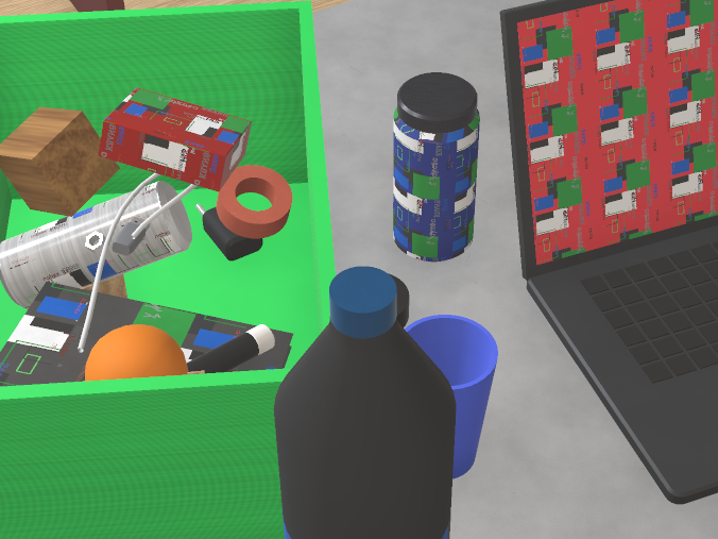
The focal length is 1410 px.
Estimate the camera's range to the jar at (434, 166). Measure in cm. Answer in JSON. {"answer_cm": 101.9}
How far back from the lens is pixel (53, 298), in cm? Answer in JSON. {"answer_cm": 98.4}
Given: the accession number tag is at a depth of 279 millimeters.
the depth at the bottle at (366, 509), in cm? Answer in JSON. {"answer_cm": 66.1}
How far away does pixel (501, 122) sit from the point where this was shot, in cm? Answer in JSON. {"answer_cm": 121.9}
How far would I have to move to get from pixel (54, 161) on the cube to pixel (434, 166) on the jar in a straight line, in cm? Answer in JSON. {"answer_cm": 27}
